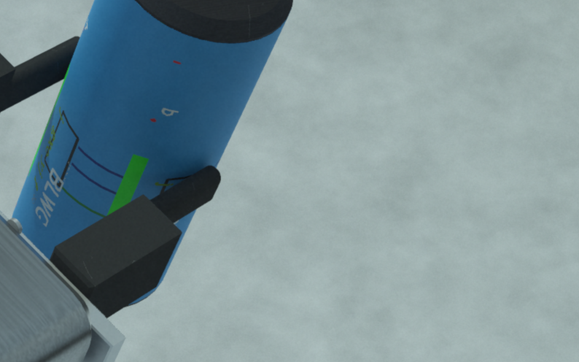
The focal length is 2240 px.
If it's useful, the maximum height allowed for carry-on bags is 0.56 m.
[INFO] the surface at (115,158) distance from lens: 0.66 m.
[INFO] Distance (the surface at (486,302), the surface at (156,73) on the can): 1.01 m.
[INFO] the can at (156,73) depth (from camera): 0.63 m.
